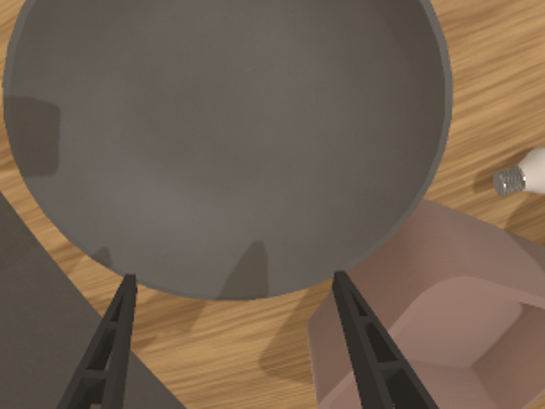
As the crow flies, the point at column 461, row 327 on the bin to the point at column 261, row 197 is 165 mm.
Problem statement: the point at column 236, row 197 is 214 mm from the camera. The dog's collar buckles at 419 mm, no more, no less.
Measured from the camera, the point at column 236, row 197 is 214 mm away.
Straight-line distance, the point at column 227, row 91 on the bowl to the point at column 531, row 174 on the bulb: 152 mm.
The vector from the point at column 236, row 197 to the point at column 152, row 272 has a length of 51 mm.
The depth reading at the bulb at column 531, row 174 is 208 mm.
